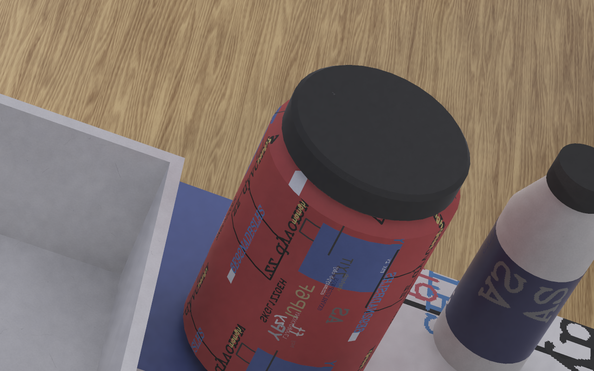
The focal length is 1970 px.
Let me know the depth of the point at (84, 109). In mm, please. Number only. 1970
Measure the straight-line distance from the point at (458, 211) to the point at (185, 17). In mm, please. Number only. 363
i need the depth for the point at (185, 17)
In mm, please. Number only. 2134
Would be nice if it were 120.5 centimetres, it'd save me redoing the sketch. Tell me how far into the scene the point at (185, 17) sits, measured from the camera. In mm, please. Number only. 2134
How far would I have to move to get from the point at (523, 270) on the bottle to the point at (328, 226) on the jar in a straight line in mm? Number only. 127
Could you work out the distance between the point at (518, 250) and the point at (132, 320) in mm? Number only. 193
